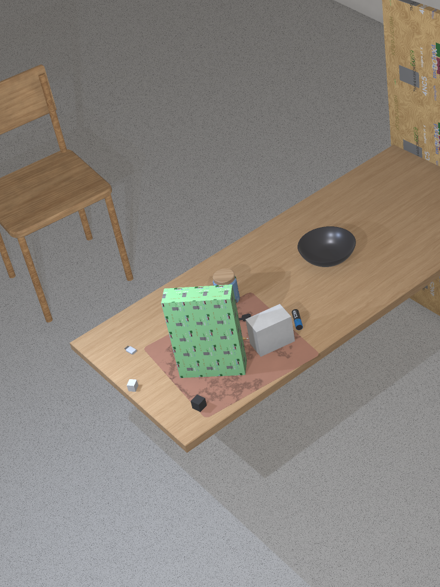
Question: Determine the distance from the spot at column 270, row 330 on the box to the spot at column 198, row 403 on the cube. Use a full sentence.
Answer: Measured in 3D, the distance from the spot at column 270, row 330 on the box to the spot at column 198, row 403 on the cube is 0.29 meters.

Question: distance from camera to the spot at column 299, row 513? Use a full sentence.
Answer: In camera coordinates, the spot at column 299, row 513 has a depth of 3.39 meters.

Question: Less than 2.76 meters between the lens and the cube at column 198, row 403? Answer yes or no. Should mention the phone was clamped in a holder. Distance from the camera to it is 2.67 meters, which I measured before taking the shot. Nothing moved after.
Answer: Yes

